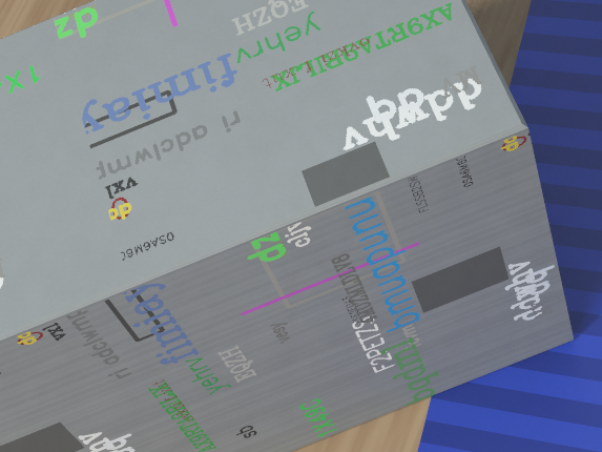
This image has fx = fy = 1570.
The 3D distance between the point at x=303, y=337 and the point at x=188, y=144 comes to 4.8 cm.
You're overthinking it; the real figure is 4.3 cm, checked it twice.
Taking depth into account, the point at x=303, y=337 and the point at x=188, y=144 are 4.3 cm apart.
